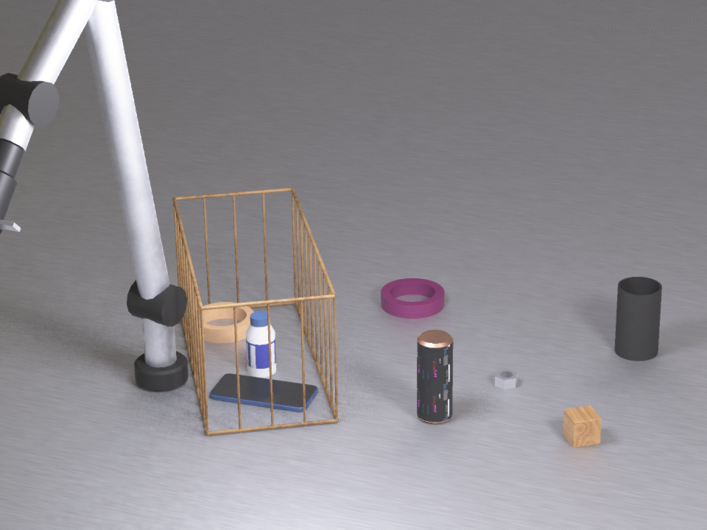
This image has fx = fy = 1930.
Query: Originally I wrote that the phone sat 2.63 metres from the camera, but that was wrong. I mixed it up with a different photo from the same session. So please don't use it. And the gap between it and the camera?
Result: 2.94 metres
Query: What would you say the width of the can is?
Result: 0.05 metres
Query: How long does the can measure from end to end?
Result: 0.14 metres
